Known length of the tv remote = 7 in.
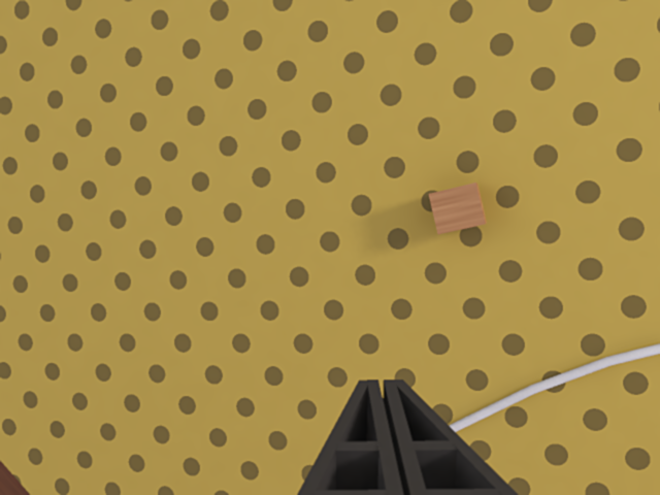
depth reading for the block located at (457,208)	12 in
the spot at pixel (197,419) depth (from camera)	14 in
